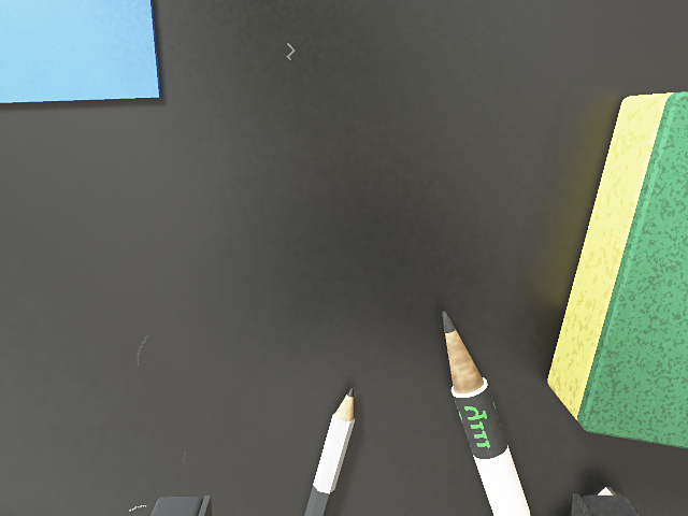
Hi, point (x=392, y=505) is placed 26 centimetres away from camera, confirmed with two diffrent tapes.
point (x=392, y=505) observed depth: 26 centimetres
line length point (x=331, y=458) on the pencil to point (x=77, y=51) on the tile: 17 centimetres
